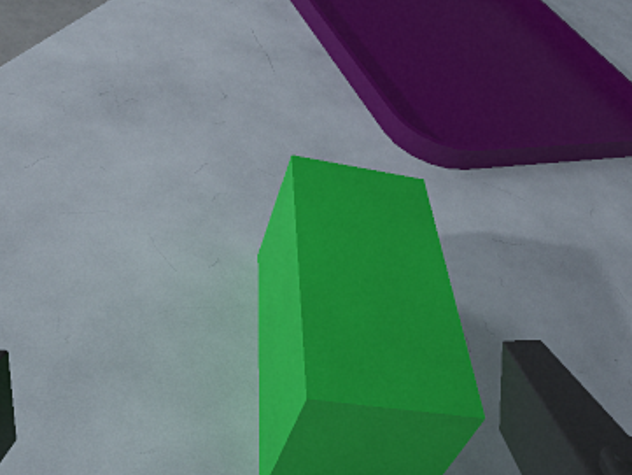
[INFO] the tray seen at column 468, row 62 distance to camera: 0.56m
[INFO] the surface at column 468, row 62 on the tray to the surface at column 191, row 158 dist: 0.25m
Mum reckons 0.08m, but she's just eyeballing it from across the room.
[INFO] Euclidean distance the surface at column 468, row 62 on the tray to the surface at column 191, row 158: 0.25m
